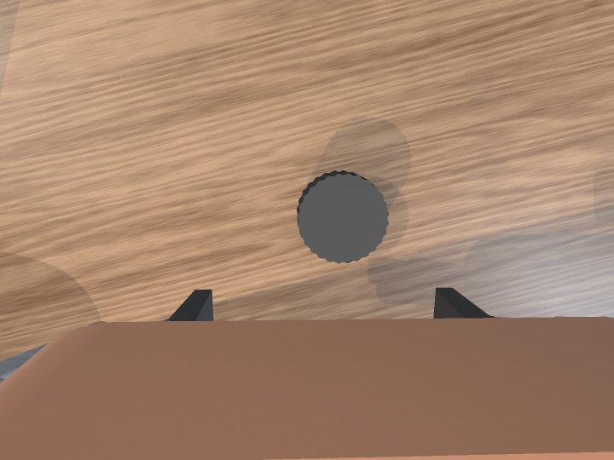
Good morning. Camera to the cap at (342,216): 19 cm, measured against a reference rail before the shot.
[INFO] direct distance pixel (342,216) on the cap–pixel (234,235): 5.8 cm
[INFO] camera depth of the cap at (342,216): 19 cm
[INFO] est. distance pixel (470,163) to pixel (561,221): 6 cm
